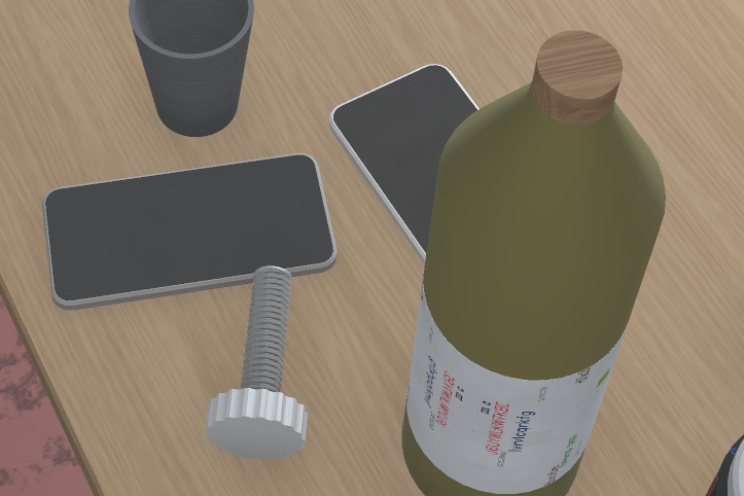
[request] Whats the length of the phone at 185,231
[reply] About 149 millimetres
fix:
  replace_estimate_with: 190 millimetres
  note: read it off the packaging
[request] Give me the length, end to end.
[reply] 190 millimetres
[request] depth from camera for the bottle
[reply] About 823 millimetres
